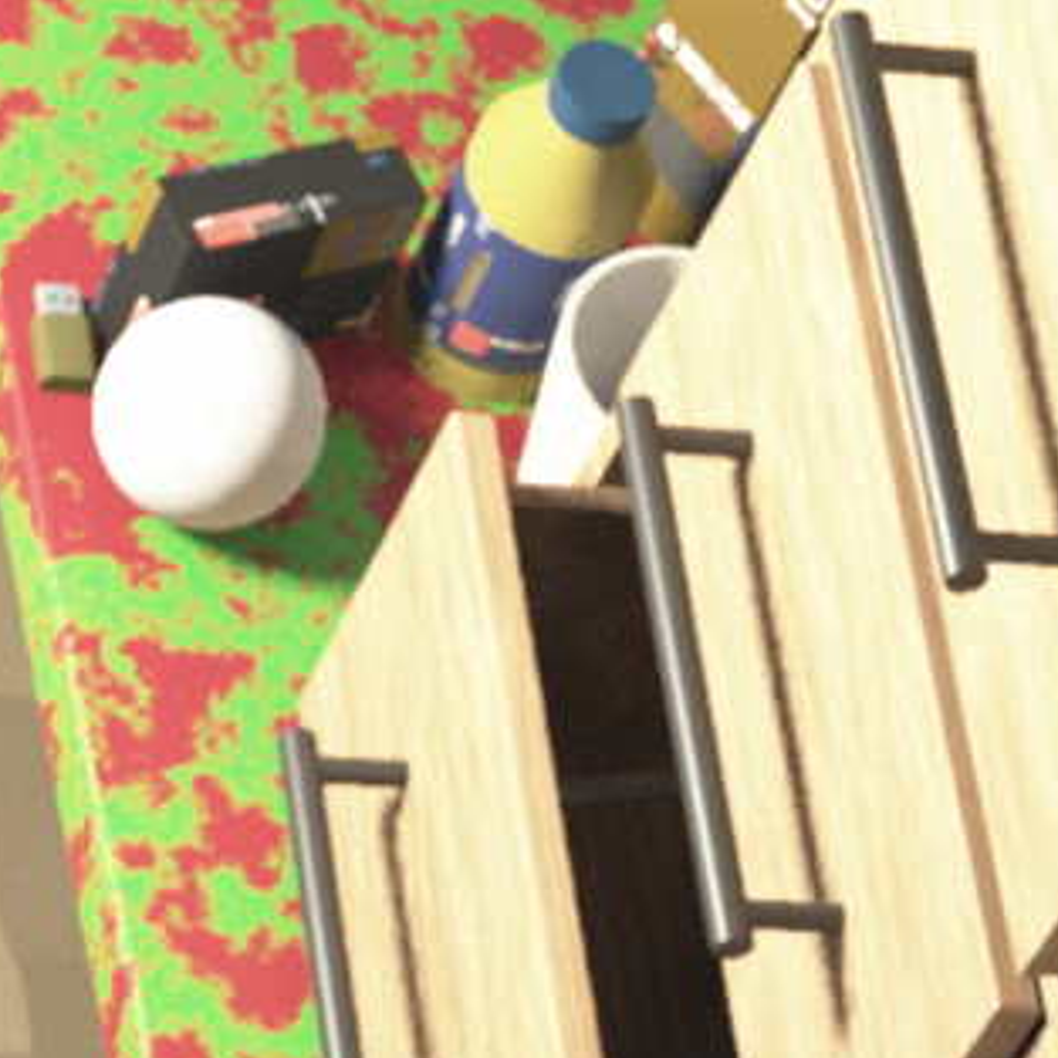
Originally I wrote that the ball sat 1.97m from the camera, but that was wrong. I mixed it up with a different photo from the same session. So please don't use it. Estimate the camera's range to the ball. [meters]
2.11m

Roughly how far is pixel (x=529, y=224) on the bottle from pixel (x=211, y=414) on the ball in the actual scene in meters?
0.11m

